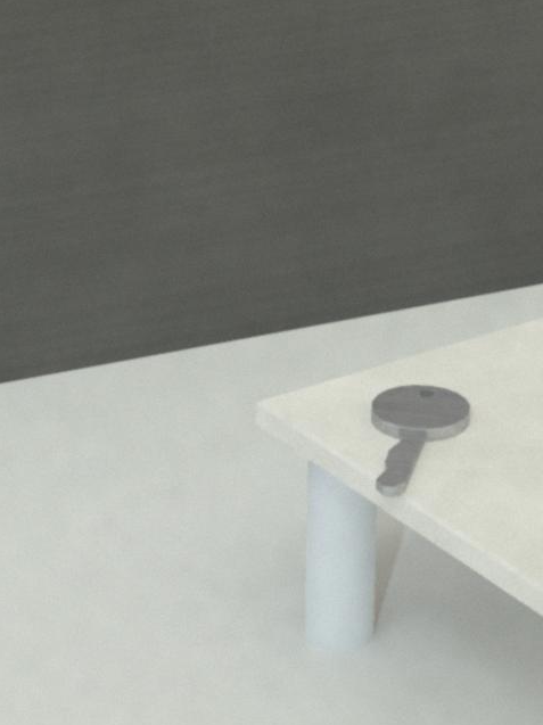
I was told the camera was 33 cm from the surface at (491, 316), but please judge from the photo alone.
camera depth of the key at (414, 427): 73.8 cm
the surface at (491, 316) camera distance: 97.1 cm
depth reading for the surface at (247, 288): 94.7 cm
